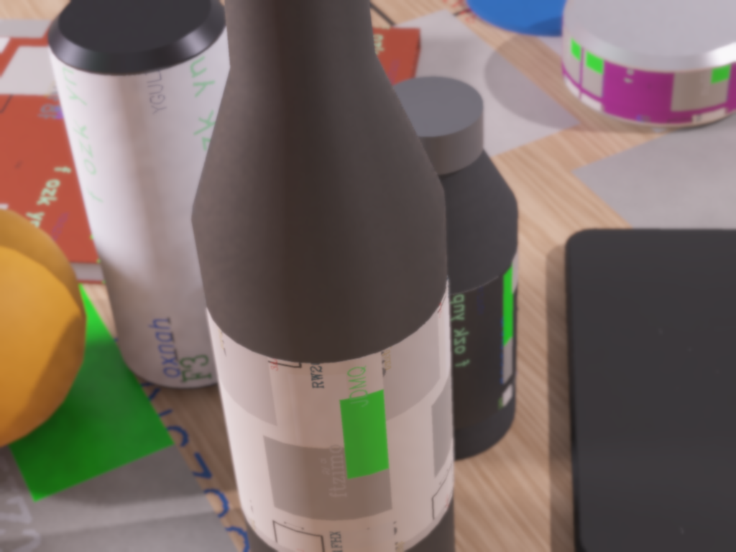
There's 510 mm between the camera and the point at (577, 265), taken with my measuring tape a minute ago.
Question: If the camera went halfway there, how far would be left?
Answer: 255 mm

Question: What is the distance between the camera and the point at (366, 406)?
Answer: 337 mm

